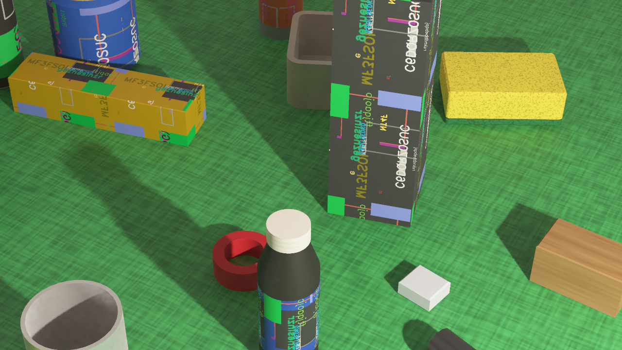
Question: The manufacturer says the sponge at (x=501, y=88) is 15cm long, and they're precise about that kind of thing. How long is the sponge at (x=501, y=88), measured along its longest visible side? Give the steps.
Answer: Actual size = 15.0 cm (given)
There's nothing to calculate: the length is 15.0 cm.
